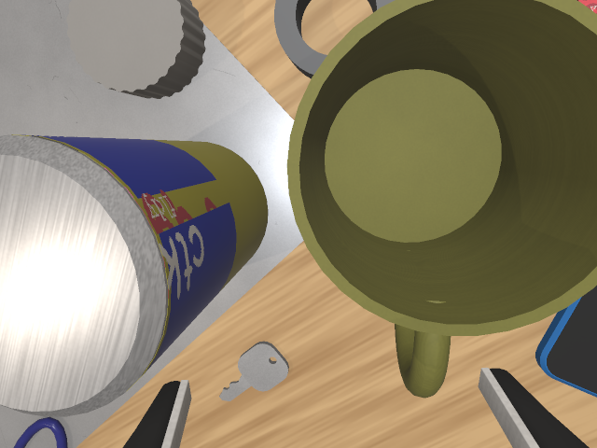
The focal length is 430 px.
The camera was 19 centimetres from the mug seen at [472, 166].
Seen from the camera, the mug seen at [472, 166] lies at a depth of 19 centimetres.
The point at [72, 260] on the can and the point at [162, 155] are 4.6 centimetres apart.
